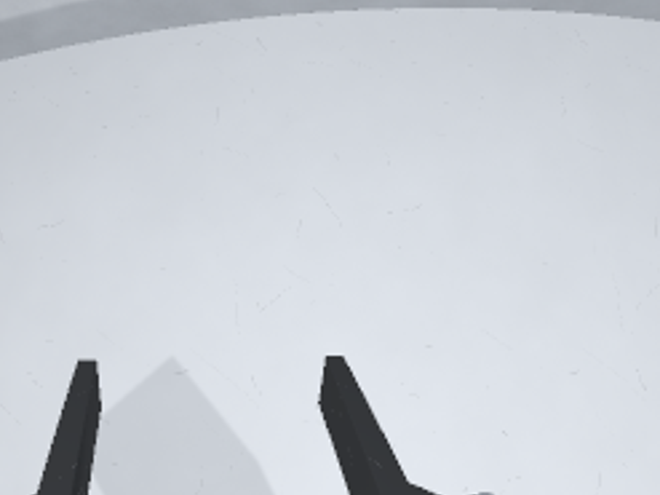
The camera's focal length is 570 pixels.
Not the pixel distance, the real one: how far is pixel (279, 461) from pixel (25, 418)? 16.1cm or so.
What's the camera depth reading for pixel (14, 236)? 34.5cm or so.
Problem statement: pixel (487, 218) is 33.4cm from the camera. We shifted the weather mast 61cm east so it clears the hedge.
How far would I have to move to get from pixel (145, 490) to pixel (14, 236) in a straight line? 19.2cm
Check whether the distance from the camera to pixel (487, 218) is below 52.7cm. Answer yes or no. Yes.
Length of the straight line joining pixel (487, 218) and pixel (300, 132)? Straight line: 12.5cm.
